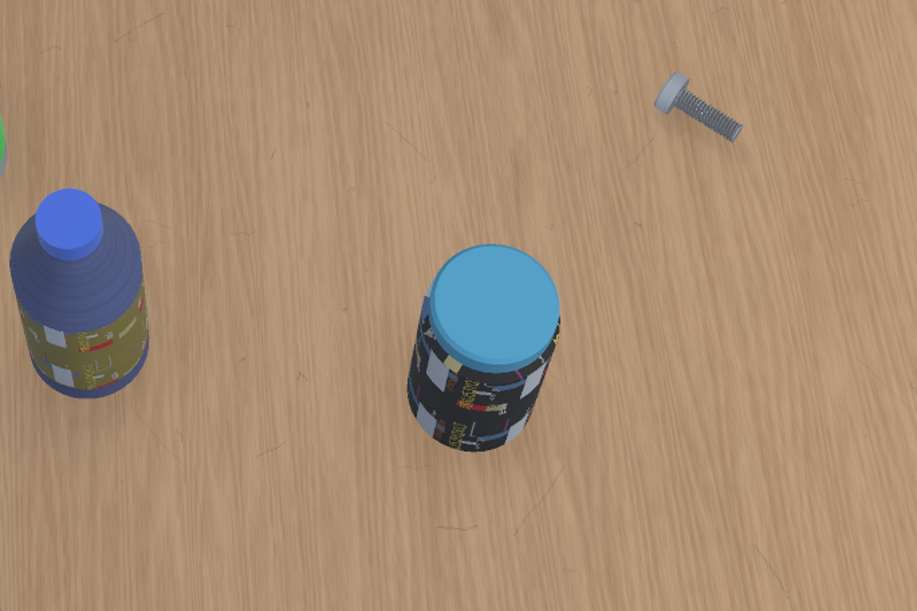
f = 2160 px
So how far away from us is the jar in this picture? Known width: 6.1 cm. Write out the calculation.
True span = 6.1 cm (given)
Edge pixels: (417, 331), (547, 364)
Span in pixels = sqrt((547 - 417)^2 + (364 - 331)^2) = 134 px
Depth = focal length * true span / span in pixels = 2160 * 6.1 / 134 = 98.3 cm
